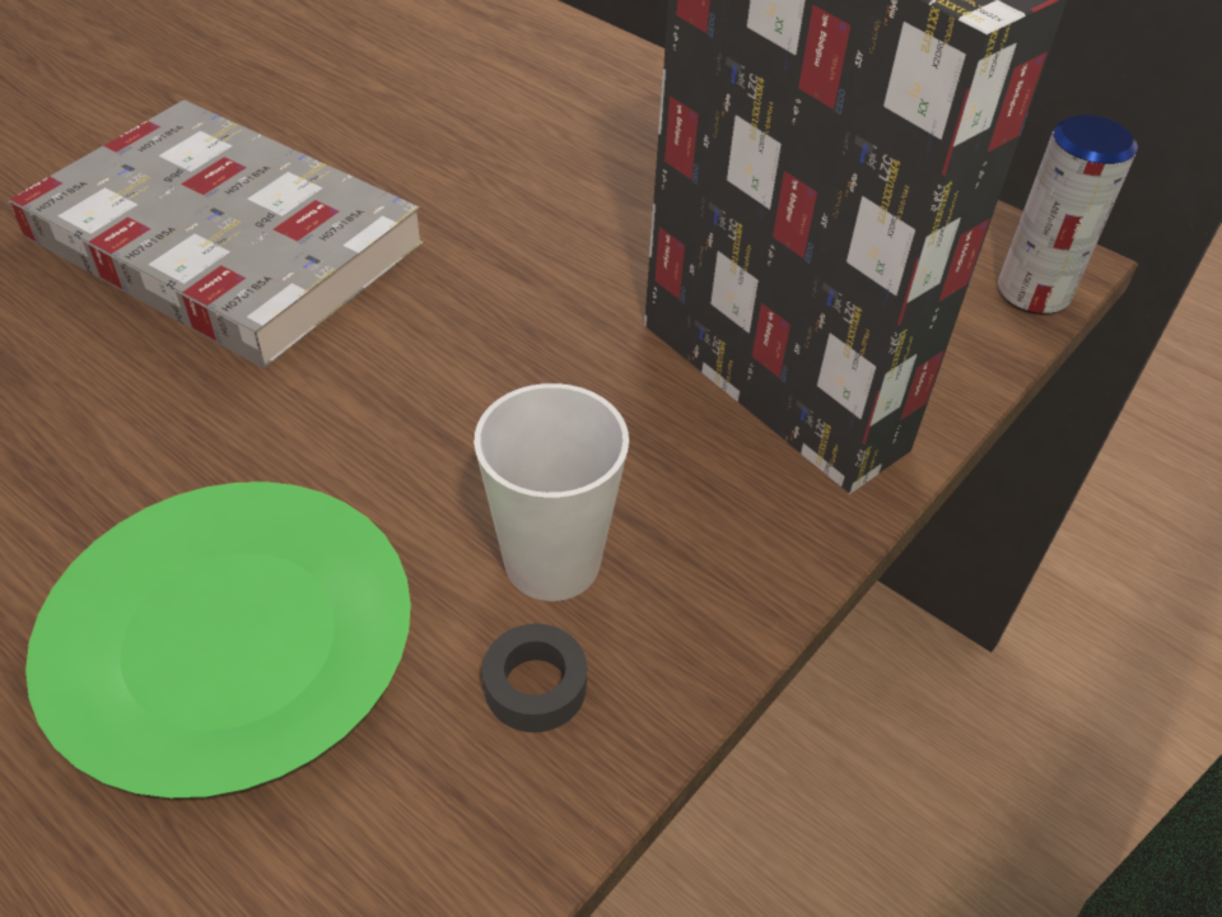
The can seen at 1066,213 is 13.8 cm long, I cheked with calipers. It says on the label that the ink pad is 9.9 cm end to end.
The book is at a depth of 80.5 cm.
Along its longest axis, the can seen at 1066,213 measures 13.8 cm.
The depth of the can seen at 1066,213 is 75.6 cm.
